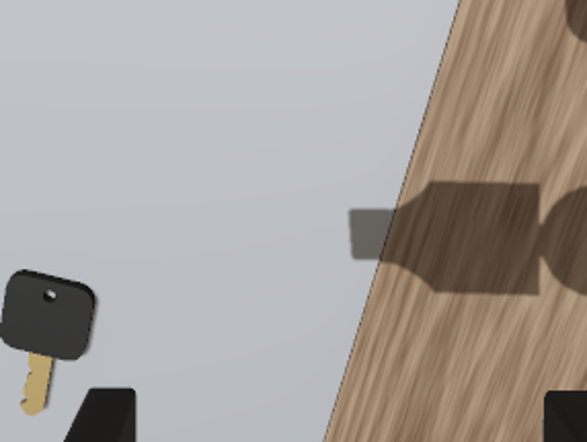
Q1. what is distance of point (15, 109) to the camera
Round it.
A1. 11 inches

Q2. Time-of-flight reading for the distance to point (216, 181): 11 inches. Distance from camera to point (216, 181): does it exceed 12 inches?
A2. nope

